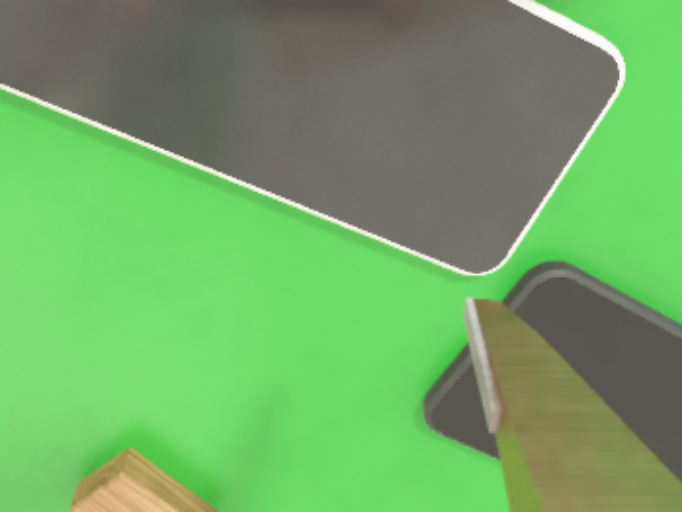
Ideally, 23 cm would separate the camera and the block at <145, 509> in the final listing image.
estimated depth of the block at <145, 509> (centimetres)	28
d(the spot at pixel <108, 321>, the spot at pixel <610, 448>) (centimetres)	19
